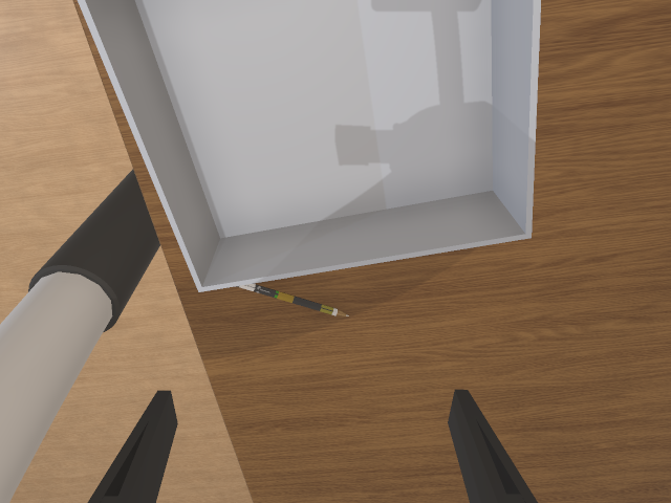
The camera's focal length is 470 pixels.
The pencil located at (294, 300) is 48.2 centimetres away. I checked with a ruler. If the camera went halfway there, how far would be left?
That would be 24.1 centimetres.
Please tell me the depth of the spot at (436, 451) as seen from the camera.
The camera is 62.9 centimetres from the spot at (436, 451).
